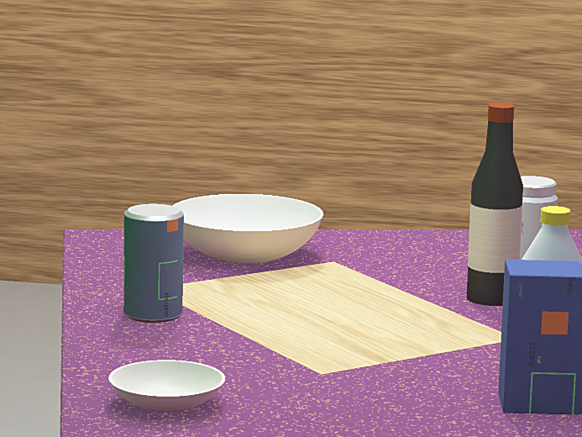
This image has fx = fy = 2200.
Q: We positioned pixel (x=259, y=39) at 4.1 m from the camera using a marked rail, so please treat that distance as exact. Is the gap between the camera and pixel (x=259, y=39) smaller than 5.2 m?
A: yes
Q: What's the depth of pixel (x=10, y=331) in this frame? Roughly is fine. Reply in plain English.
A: Pixel (x=10, y=331) has a depth from the camera of 4 m.
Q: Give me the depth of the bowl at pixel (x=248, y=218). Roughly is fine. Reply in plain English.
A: The distance between the lens and the bowl at pixel (x=248, y=218) is 2.1 m.
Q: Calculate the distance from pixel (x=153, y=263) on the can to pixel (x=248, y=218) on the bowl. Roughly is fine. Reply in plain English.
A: Going straight from pixel (x=153, y=263) on the can to pixel (x=248, y=218) on the bowl covers 0.3 m.
